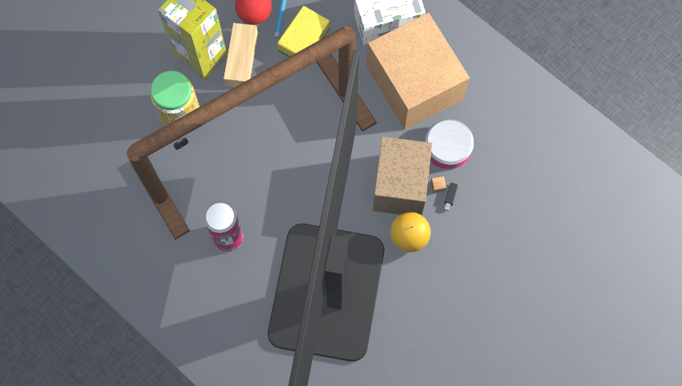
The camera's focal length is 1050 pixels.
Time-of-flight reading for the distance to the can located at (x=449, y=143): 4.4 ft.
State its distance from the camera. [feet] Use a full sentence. The distance from the camera to the can located at (x=449, y=143) is 4.4 ft.
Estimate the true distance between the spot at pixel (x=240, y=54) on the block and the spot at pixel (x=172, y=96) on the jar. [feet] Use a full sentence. The Euclidean distance from the spot at pixel (x=240, y=54) on the block to the spot at pixel (x=172, y=96) on the jar measures 0.4 ft.
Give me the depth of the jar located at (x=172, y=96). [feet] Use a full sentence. The jar located at (x=172, y=96) is at a depth of 4.2 ft.
